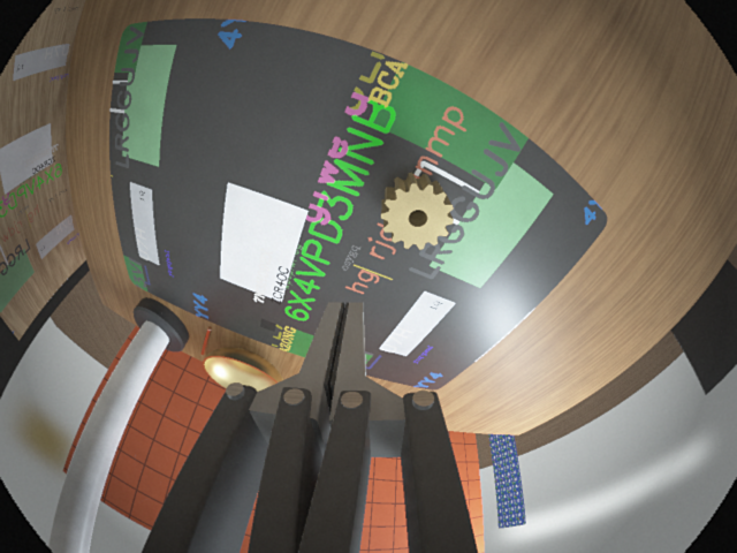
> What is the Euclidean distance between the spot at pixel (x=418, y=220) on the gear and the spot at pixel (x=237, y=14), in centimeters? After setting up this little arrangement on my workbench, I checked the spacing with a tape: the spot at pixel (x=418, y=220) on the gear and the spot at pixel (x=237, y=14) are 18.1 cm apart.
It's 18.1 cm, as stated.
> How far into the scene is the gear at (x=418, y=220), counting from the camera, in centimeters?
The camera is 15.7 cm from the gear at (x=418, y=220).
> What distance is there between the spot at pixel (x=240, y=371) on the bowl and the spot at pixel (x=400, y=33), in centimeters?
Straight line: 39.9 cm.
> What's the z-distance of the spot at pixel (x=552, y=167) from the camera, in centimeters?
Depth: 13.6 cm.
